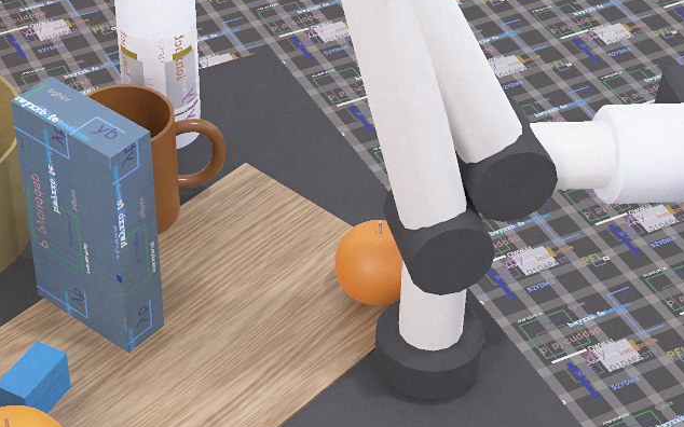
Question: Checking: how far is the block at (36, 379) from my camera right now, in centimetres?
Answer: about 110.1 centimetres

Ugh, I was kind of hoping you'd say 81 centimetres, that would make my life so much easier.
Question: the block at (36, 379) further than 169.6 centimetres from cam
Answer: no

